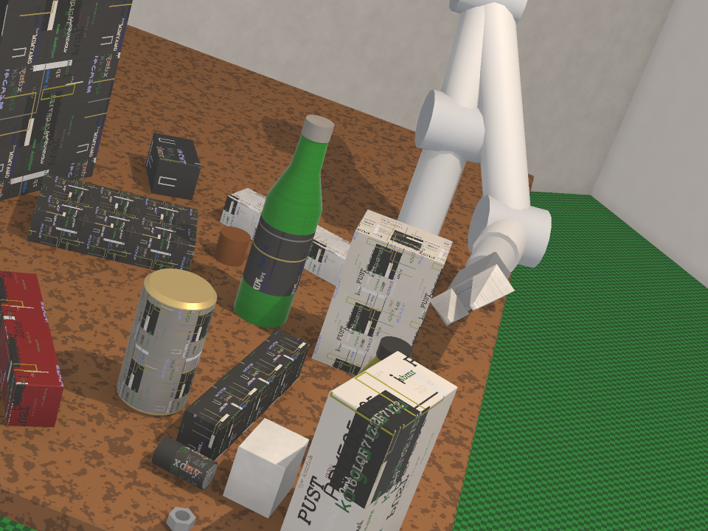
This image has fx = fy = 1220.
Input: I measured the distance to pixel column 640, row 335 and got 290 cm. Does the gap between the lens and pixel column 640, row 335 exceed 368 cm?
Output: Nope.
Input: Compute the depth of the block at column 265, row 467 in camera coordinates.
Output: About 75.5 cm.
